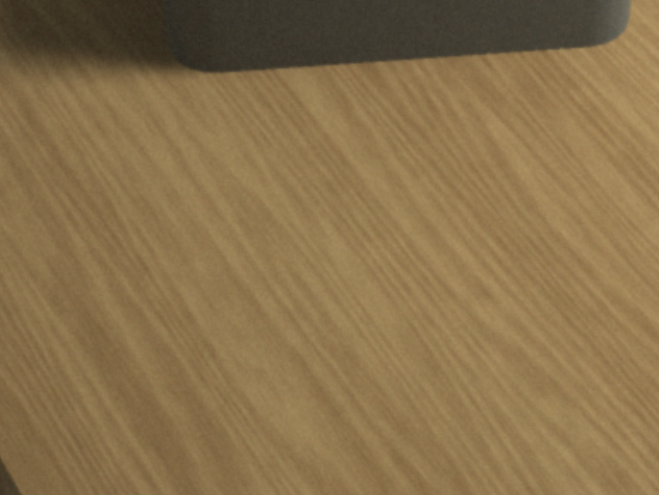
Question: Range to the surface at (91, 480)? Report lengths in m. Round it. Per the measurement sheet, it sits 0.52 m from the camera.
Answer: 0.52 m

